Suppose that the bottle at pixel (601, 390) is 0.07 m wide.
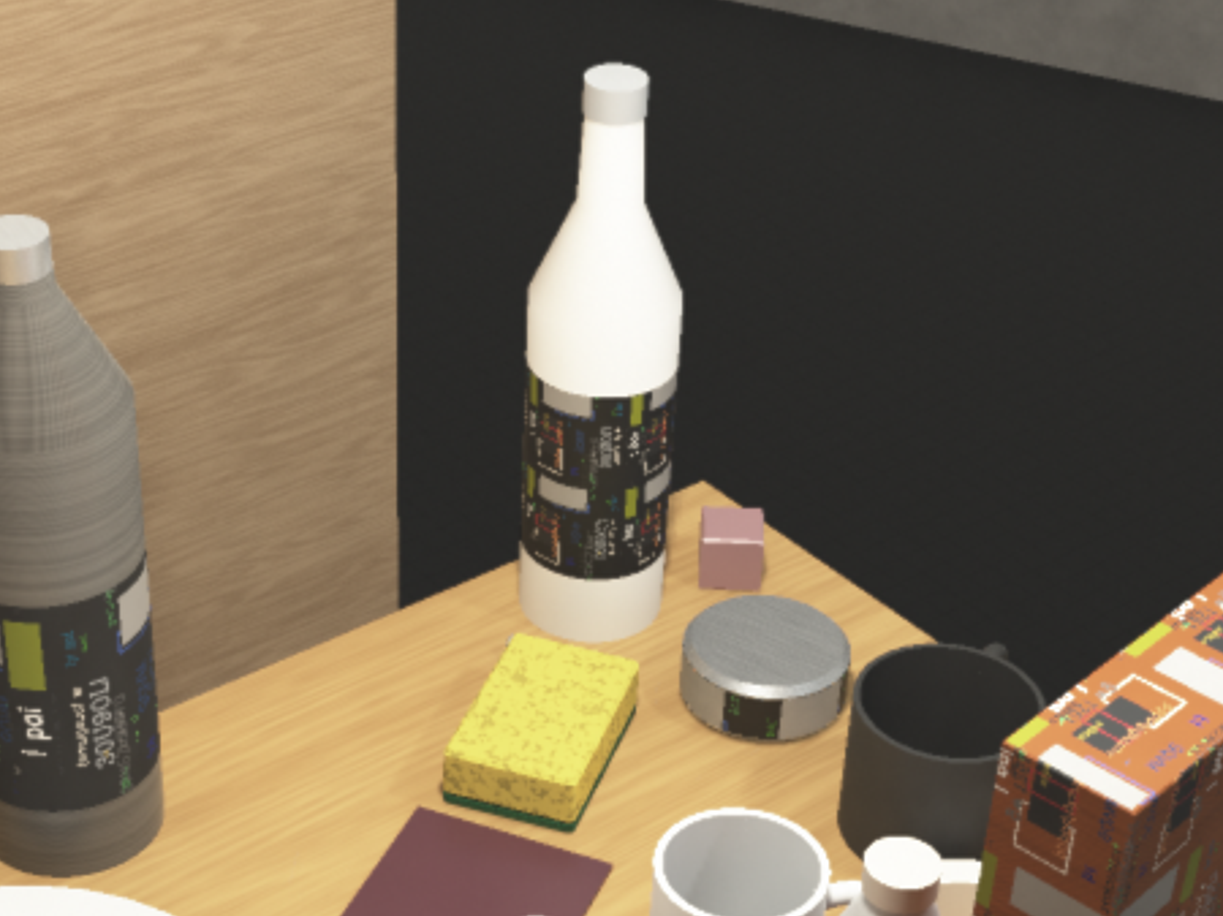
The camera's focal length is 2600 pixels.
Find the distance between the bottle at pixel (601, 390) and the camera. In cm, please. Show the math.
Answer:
Actual span = 7.0 cm (as stated)
Endpoints: (529, 350), (678, 356)
Span in the image = √((678 − 529)² + (356 − 350)²) = 149 px
Distance from the camera = focal length × actual span / span in the image = 2600 × 7.0 / 149 = 122.1 cm
